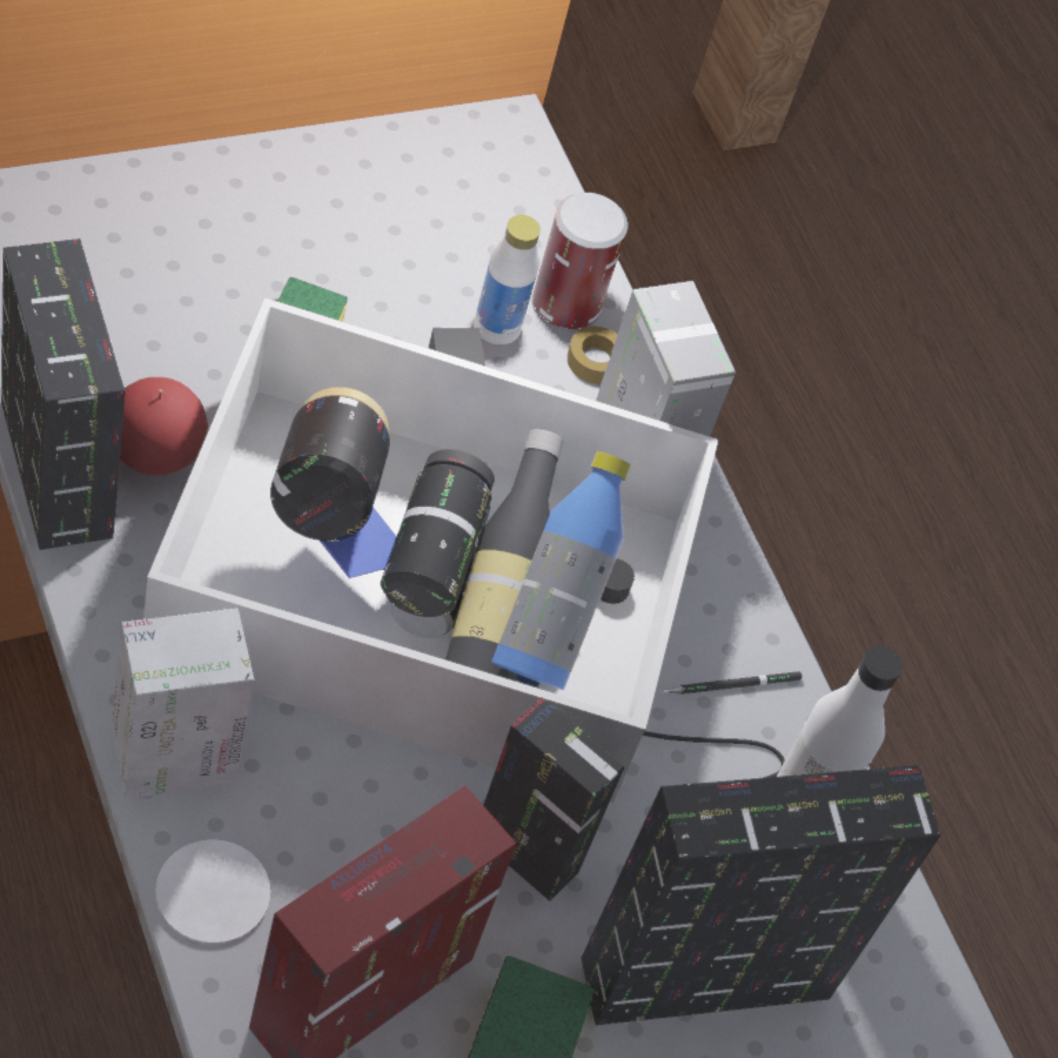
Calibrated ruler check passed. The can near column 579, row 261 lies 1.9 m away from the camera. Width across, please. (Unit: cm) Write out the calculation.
Depth ≈ 190.0 cm (your figure)
Edges: (546, 250), (613, 271)
Span in pixels = √((613 − 546)² + (271 − 250)²) = 70 px
Focal length ≈ 2430 px
True span = depth × span in pixels ÷ focal length = 190.0 × 70 ÷ 2430 = 5.5 cm
